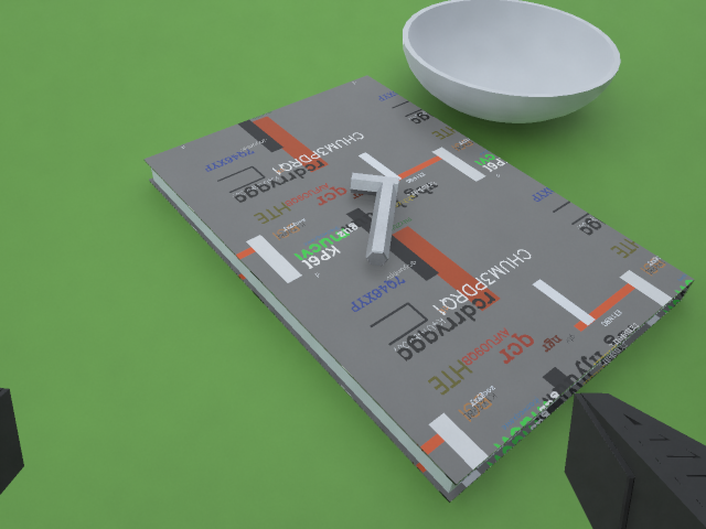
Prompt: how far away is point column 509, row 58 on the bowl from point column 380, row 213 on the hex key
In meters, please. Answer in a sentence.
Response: In the real scene, point column 380, row 213 on the hex key and point column 509, row 58 on the bowl are separated by 0.182 meters, point to point.

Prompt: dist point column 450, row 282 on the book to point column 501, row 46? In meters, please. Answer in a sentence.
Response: Going straight from point column 450, row 282 on the book to point column 501, row 46 covers 0.205 meters.

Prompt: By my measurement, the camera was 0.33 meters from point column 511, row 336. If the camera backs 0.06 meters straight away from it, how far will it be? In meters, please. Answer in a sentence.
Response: That comes to 0.39 meters.

